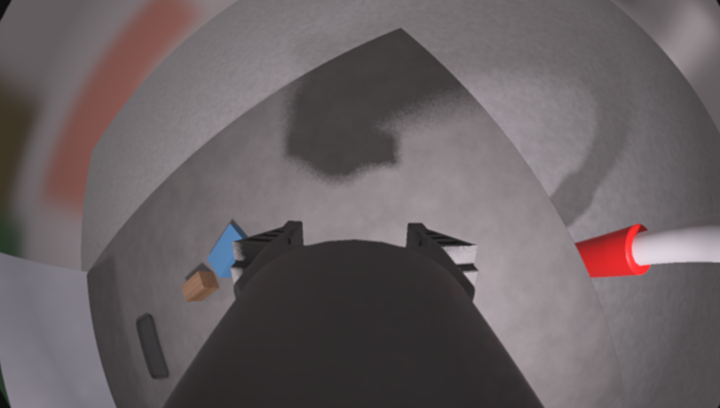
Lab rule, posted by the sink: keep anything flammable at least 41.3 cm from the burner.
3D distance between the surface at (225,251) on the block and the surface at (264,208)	10.6 cm.
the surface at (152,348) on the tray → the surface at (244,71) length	239.5 cm.
